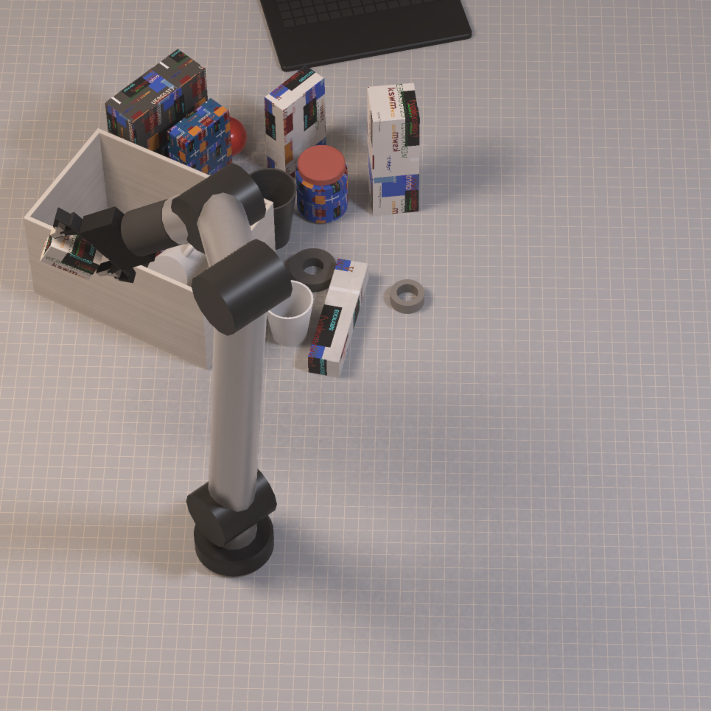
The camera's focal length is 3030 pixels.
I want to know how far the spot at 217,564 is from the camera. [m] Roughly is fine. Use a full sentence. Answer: The depth of the spot at 217,564 is 4.2 m.
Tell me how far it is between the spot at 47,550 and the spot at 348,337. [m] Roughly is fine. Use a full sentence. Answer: The direct distance between the spot at 47,550 and the spot at 348,337 works out to 0.6 m.
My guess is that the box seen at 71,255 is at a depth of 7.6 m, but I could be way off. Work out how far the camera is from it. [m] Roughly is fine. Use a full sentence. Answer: Seen from the camera, the box seen at 71,255 lies at a depth of 4.1 m.
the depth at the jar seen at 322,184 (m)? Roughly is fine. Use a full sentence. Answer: In camera coordinates, the jar seen at 322,184 has a depth of 4.5 m.
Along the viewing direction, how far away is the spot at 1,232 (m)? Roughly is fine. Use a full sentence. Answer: Measured from the camera, the spot at 1,232 is 4.6 m away.
